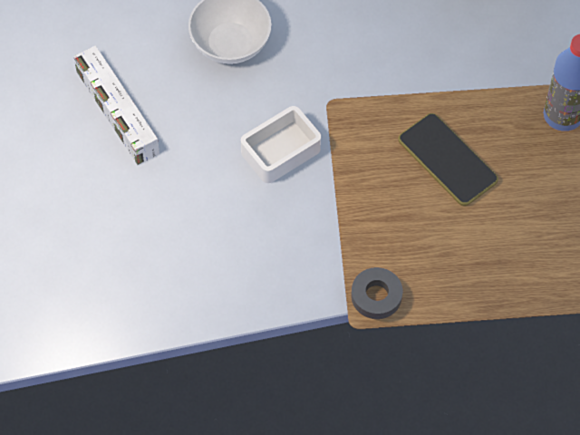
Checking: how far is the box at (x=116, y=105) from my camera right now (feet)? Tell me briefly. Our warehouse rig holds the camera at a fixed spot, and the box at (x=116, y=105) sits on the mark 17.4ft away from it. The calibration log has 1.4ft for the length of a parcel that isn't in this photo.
You said it's 17.4ft.

